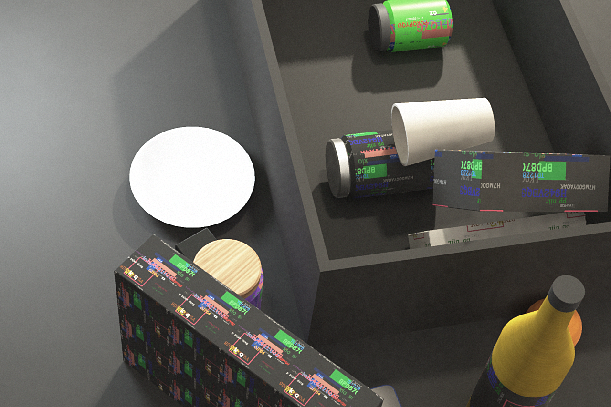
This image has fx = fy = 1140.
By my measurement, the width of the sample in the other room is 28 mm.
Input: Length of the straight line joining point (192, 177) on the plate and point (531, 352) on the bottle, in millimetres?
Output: Close to 529 mm.
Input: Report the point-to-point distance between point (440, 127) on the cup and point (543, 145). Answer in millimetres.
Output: Looks like 247 mm.
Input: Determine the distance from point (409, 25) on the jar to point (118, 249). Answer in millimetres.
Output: I get 501 mm.
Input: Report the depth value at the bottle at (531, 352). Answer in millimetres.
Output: About 1102 mm from the camera.
